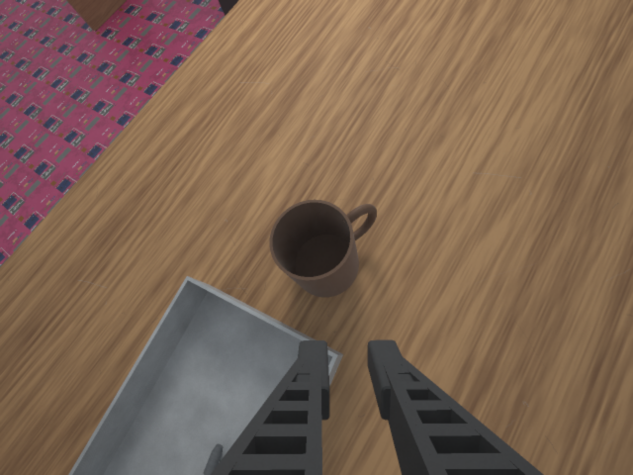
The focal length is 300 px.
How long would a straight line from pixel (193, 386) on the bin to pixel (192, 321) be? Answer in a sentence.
My estimate is 74 mm.
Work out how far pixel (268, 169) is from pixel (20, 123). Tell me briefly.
About 2621 mm.
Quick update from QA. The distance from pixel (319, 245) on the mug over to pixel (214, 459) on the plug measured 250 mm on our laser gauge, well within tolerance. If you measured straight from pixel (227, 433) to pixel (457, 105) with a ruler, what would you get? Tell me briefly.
494 mm
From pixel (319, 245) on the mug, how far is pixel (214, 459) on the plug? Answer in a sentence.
It comes to 250 mm.
